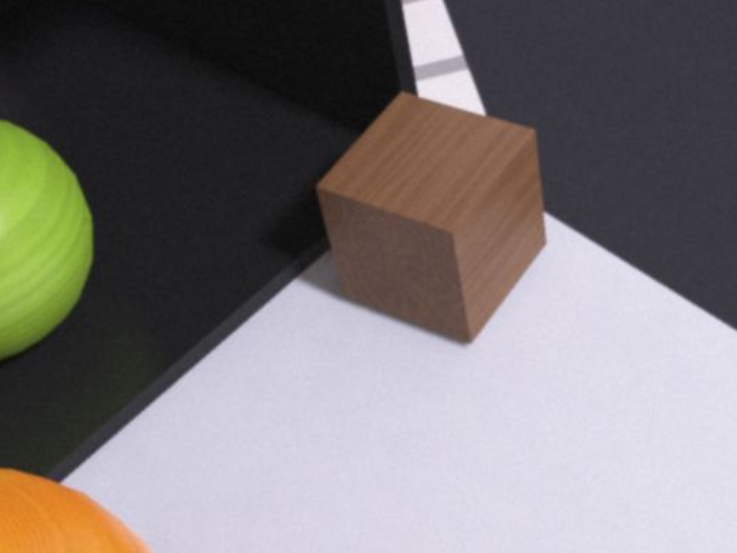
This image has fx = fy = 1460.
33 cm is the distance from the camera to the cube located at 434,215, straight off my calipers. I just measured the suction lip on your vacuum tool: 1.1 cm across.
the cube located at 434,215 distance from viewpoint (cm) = 33
